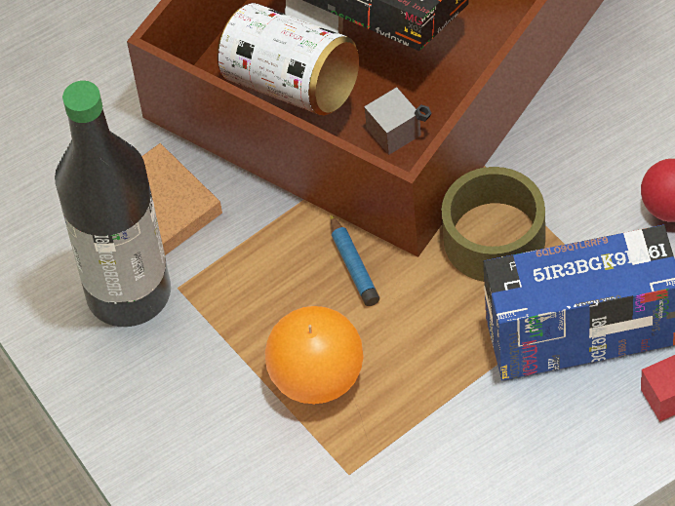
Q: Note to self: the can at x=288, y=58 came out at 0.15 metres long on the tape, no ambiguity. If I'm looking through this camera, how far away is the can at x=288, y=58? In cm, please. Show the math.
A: Real size = 15.0 cm (as stated)
Edge pixels: (222, 33), (354, 83)
Apparent size = sqrt((354 - 222)**2 + (83 - 33)**2) = 141 px
Focal length ~ 2940 px
Depth = focal length * real size / apparent size = 2940 * 15.0 / 141 = 312.8 cm
